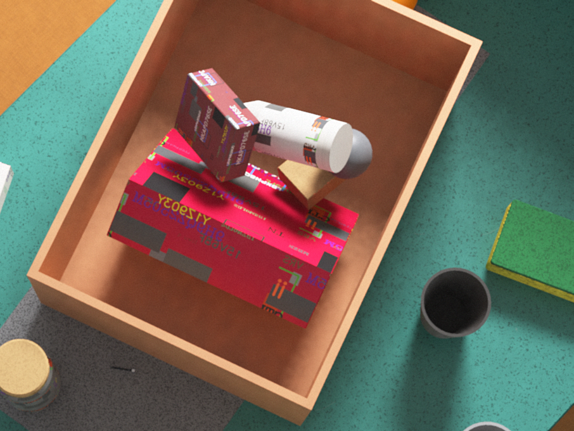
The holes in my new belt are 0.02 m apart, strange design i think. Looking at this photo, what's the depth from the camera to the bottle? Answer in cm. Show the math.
True size ≈ 9.1 cm
Edges: (259, 126), (350, 150)
Size in pixels = √((350 - 259)² + (150 - 126)²) = 94 px
Focal length ≈ 1810 px
Distance from the camera = focal length × true size / size in pixels = 1810 × 9.1 / 94 = 175.2 cm
